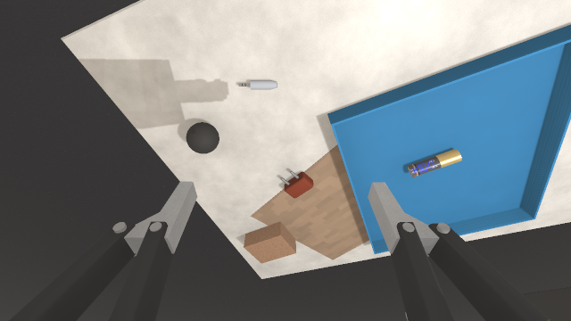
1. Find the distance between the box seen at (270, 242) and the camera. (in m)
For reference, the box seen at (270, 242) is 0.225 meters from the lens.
0.225
